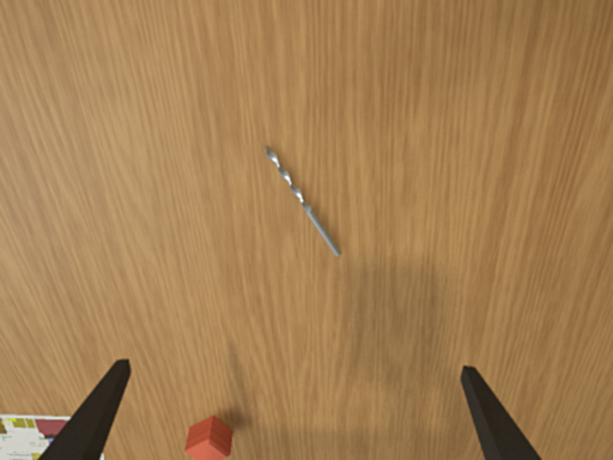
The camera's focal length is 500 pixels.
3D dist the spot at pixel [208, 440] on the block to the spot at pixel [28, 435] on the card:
10.1 cm
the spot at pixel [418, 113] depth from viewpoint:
17.6 cm
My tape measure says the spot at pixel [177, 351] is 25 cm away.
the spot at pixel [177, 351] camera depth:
25 cm
